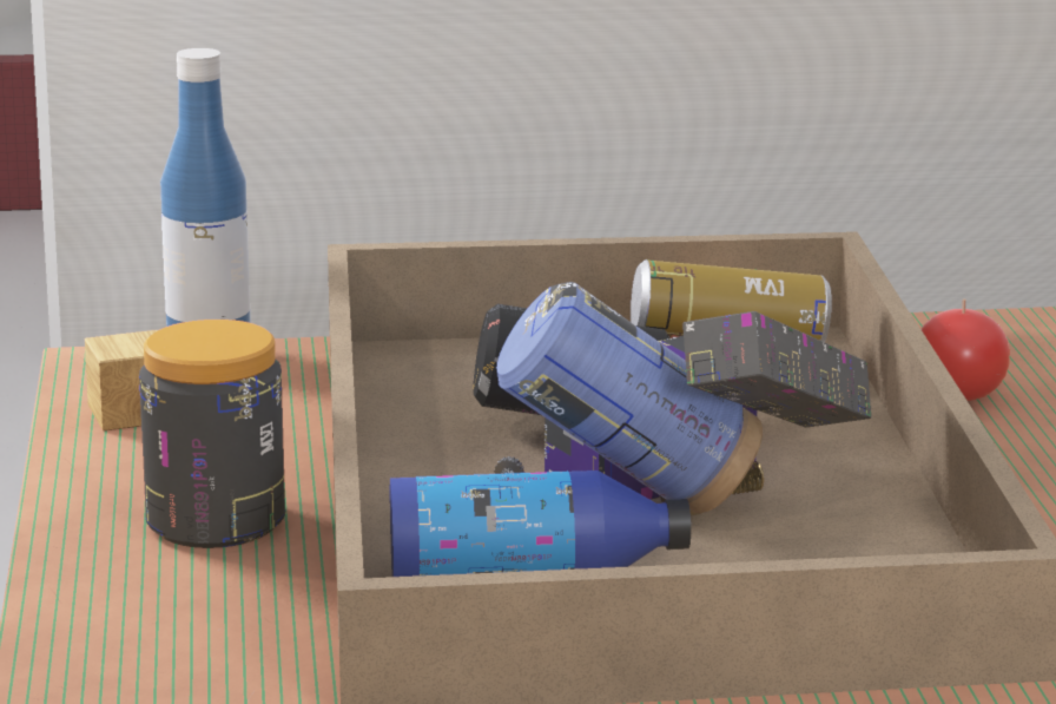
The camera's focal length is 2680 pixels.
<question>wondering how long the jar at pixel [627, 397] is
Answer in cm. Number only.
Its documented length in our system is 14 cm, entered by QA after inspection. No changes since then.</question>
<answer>14</answer>
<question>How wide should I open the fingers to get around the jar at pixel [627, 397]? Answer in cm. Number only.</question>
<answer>6</answer>
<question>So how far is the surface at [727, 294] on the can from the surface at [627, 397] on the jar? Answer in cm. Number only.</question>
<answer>24</answer>
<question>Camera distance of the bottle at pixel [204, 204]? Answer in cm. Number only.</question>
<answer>162</answer>
